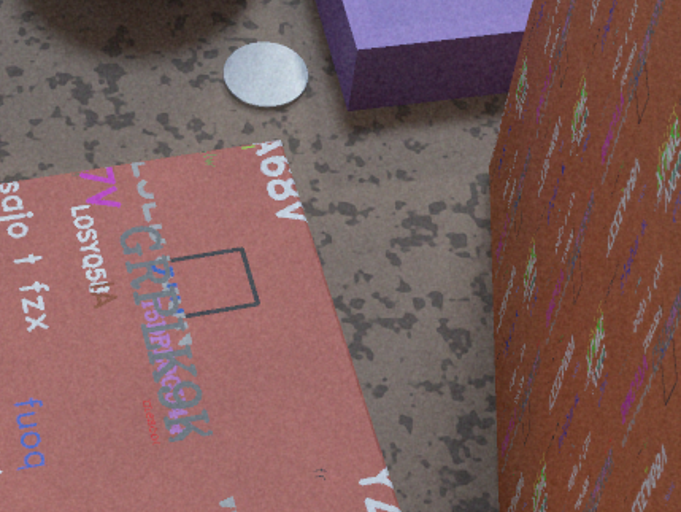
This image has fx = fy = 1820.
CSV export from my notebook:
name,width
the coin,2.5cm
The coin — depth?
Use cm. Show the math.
Physical size = 2.5 cm (from the question)
Edges: (223, 76), (307, 76)
Size in pixels = 307 - 223 = 84 px
Depth = focal length * physical size / size in pixels = 1820 * 2.5 / 84 = 54.2 cm
